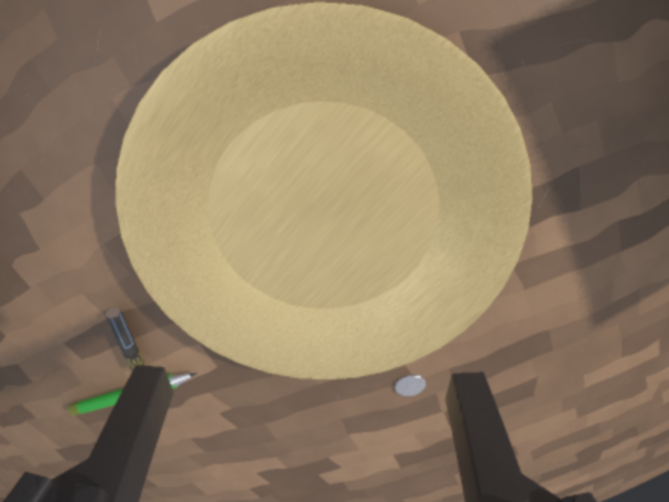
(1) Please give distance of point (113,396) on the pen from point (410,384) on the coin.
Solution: ~200 millimetres
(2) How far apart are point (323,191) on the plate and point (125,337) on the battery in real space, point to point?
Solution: ~145 millimetres
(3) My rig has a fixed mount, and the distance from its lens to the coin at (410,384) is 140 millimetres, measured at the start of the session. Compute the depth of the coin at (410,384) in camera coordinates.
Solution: 140 millimetres
